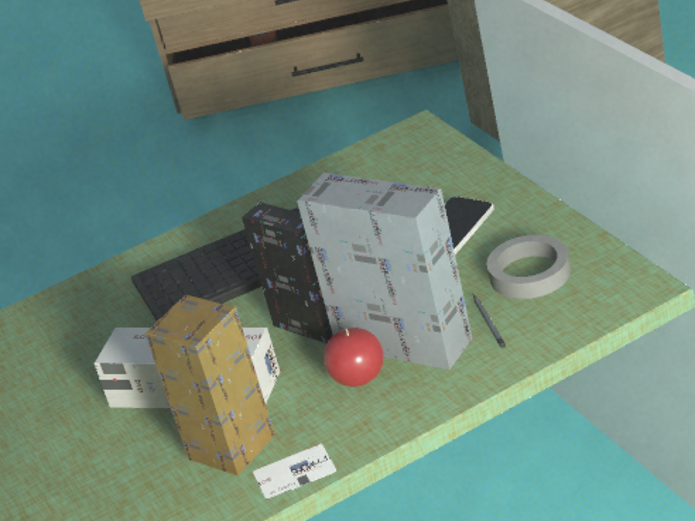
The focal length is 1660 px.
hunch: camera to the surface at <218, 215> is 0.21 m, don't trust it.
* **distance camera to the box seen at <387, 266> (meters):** 1.93
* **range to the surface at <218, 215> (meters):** 2.38
